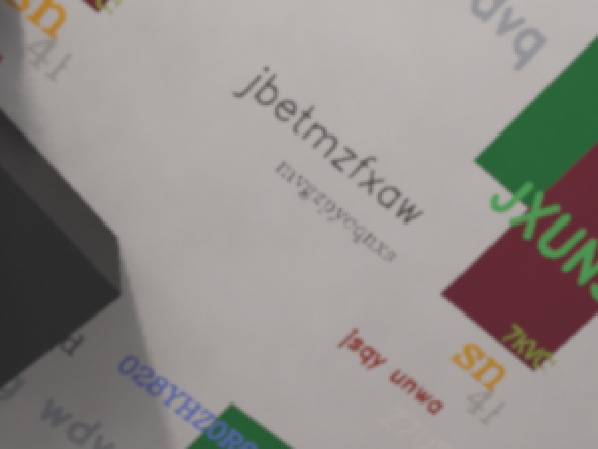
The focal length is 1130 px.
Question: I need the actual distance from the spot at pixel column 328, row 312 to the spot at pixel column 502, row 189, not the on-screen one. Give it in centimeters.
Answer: 8.8

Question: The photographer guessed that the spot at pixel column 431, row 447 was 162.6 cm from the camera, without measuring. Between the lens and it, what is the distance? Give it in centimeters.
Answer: 53.7

